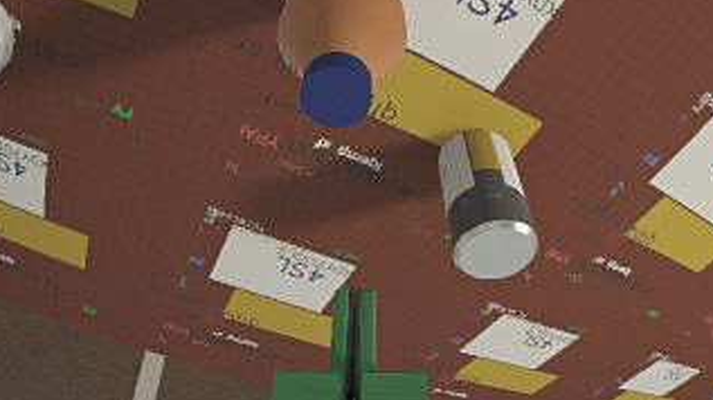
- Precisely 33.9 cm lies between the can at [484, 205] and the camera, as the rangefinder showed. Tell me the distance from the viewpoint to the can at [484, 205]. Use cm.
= 33.9
